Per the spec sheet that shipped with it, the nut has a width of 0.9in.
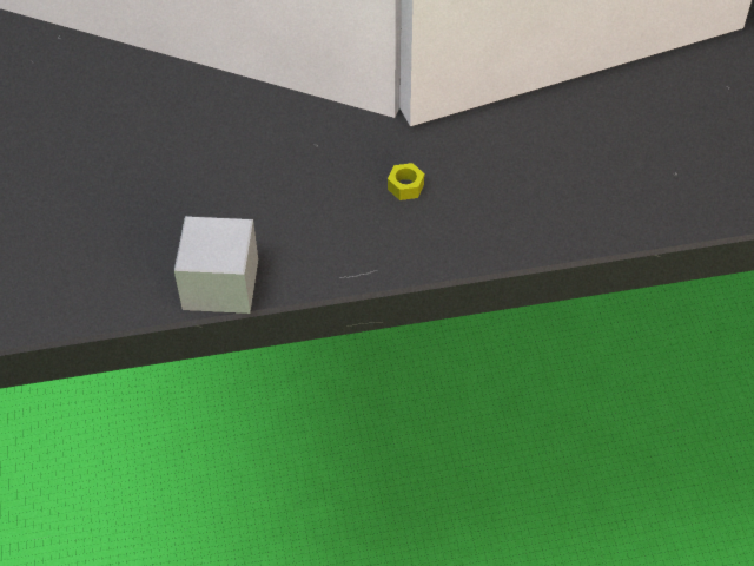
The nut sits 33.5in from the camera.
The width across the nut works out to 0.9in.
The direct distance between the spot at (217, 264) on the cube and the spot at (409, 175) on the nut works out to 6.2in.
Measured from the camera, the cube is 30in away.
